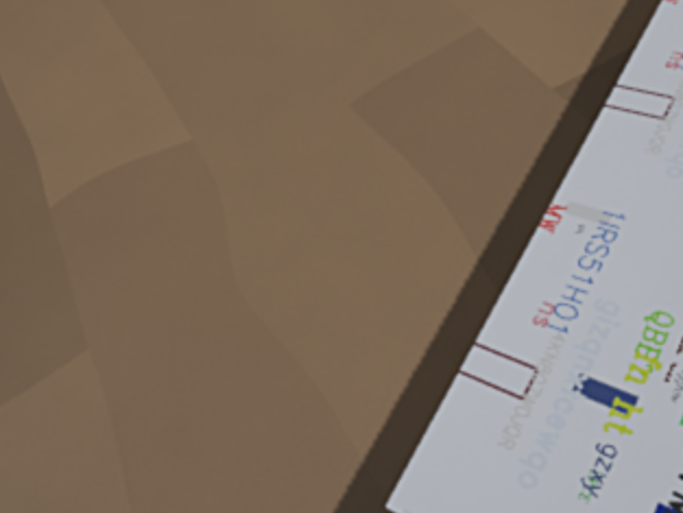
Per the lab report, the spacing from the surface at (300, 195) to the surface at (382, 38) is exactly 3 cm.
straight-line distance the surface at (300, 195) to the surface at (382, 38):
3 cm
